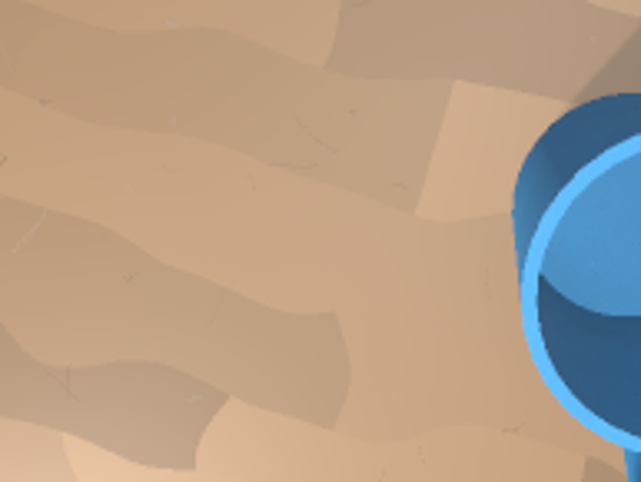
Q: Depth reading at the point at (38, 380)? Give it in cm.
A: 32.8 cm
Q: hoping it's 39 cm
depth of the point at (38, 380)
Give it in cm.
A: 32.8 cm
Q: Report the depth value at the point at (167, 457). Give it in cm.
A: 32.6 cm
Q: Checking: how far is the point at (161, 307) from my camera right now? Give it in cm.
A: 31.7 cm
